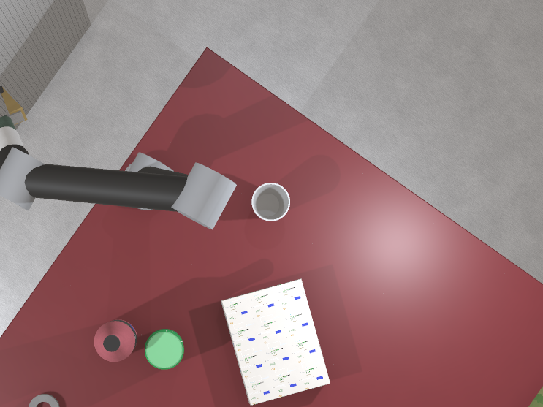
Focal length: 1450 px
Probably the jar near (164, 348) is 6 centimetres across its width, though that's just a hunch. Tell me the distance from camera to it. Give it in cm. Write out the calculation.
Physical size ~ 7.4 cm
Opposite edges: (145, 349), (183, 349)
Size in the image = 183 - 145 = 38 px
Distance = focal length * physical size / size in the image = 1450 * 7.4 / 38 = 282.4 cm
